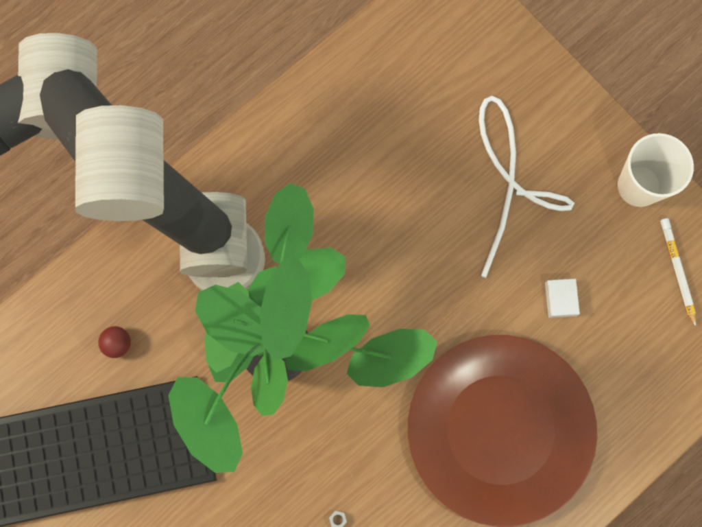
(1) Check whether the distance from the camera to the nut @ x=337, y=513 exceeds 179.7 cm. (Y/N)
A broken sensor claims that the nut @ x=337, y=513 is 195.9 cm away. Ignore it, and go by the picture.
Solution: N
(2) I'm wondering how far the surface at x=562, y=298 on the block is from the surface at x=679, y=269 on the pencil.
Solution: Straight-line distance, the surface at x=679, y=269 on the pencil to the surface at x=562, y=298 on the block: 15.7 cm.
